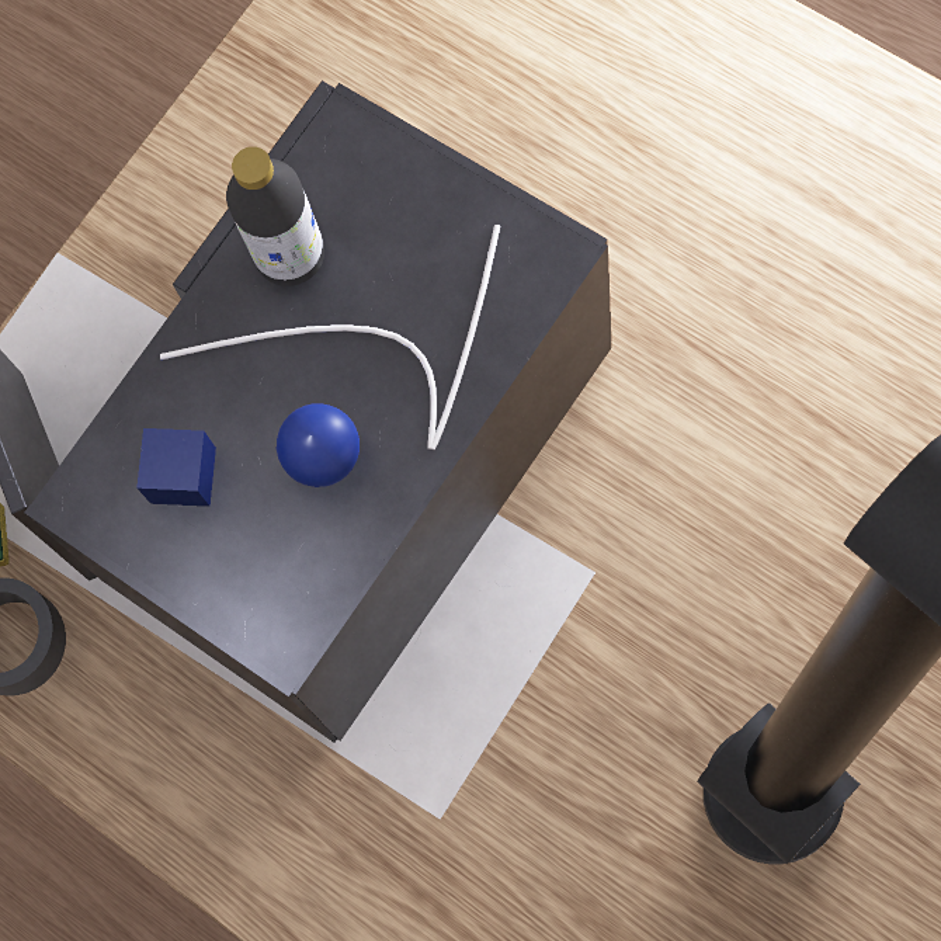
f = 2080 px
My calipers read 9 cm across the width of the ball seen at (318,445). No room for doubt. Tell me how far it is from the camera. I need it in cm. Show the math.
Actual span ≈ 9.0 cm, as given
Edges: (277, 445), (358, 445)
Span in the image = 358 − 277 = 81 px
Distance = focal length × actual span ÷ span in the image = 2080 × 9.0 ÷ 81 = 231.1 cm
